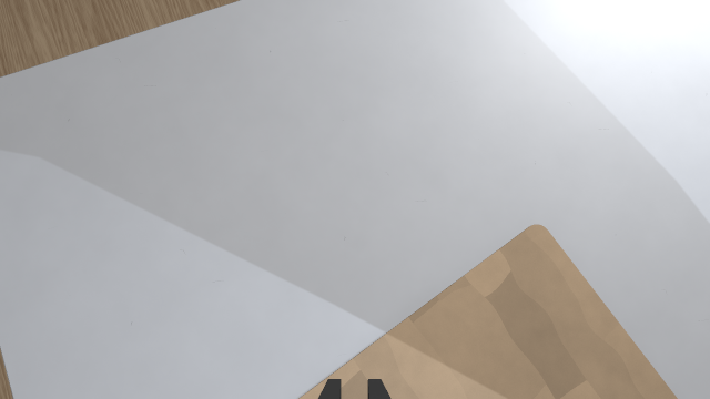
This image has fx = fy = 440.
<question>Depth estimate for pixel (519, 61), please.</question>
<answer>Looks like 45.3 cm.</answer>
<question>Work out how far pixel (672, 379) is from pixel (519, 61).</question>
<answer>It's about 33.2 cm.</answer>
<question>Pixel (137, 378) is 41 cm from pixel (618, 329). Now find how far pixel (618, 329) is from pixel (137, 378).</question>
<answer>That's given as 41 cm.</answer>
